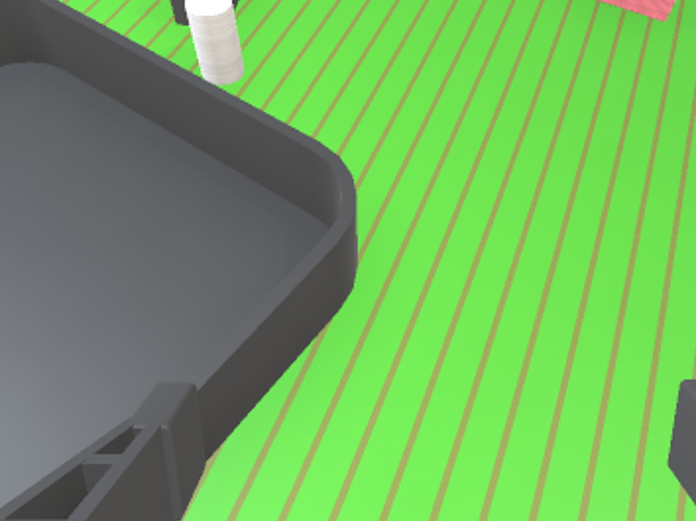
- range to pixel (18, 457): 25.1cm
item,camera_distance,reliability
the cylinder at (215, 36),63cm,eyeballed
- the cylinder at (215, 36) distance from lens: 35.5cm
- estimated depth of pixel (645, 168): 34cm
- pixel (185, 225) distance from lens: 31.7cm
